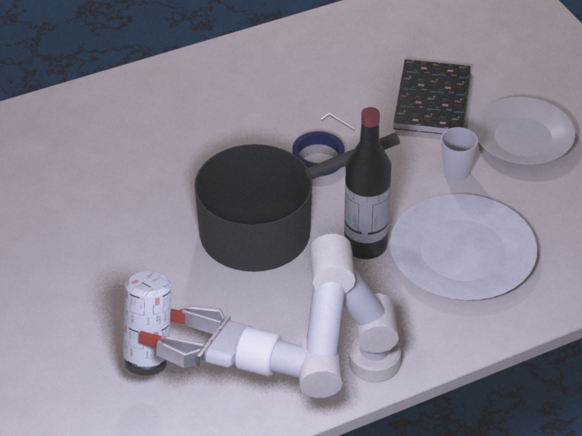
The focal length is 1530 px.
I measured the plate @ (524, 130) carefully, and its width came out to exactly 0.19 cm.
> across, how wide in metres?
It looks closer to 0.19 m, so I'd double-check that 0.19 cm.
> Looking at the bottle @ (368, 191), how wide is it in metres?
0.07 m.
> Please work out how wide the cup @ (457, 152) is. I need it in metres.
0.06 m.
